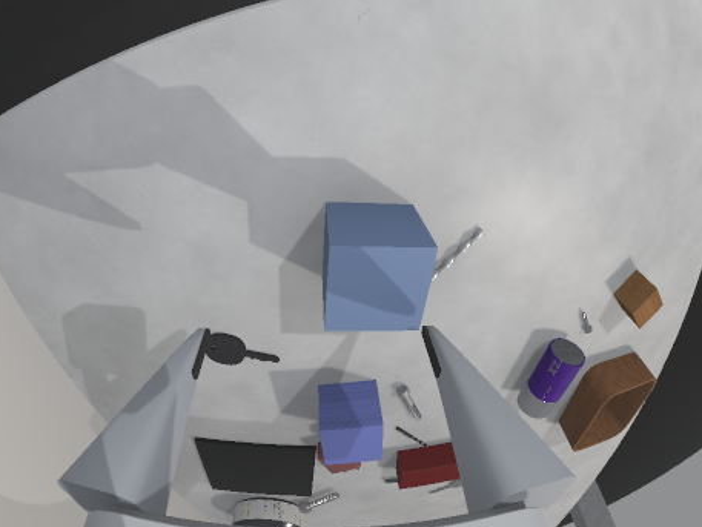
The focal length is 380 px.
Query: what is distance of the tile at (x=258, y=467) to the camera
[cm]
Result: About 32.9 cm
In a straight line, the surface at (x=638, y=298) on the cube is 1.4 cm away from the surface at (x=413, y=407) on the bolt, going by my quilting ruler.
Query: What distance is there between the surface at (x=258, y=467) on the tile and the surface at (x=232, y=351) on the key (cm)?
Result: About 16.5 cm
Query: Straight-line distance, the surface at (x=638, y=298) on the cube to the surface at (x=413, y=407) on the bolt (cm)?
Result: 1.4 cm can't be right. It looks like about 19.3 cm.
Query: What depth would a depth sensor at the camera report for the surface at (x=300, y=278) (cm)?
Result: About 22 cm
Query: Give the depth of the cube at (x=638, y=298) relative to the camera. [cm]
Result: About 23.6 cm
